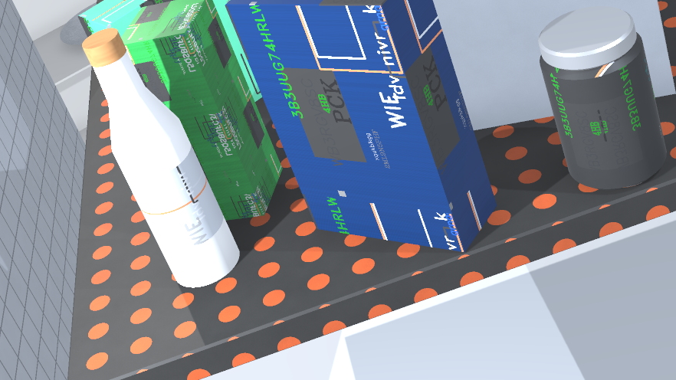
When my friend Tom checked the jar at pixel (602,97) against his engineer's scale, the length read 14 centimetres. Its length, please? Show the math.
Physical span ≈ 14.0 cm (your figure)
So the length is 14.0 cm.
